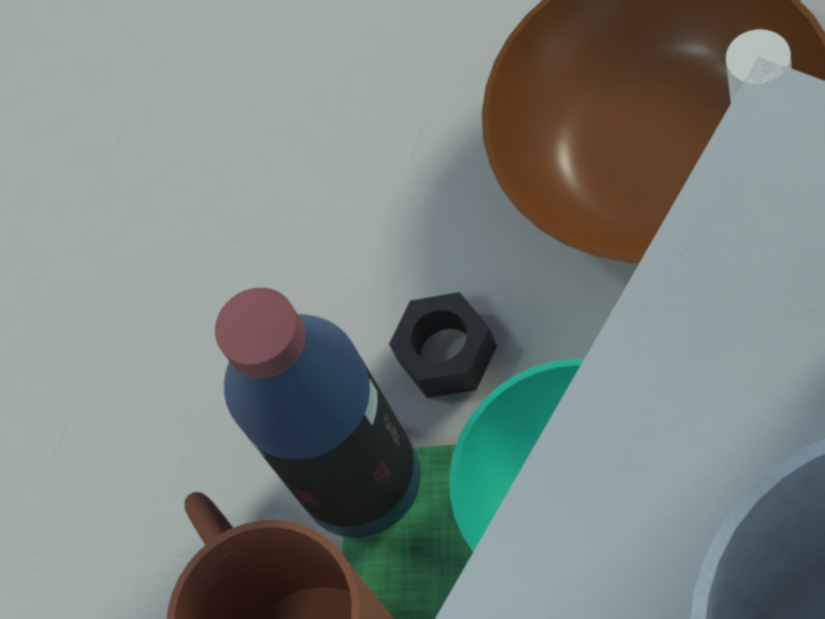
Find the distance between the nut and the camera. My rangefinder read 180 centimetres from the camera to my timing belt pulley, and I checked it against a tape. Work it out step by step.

Real size ≈ 4.0 cm
Edge pixels: (407, 373), (479, 316)
Apparent size = sqrt((479 - 407)^2 + (373 - 316)^2) = 92 px
Focal length ≈ 1880 px
Depth = focal length * real size / apparent size = 1880 * 4.0 / 92 = 81.7 cm
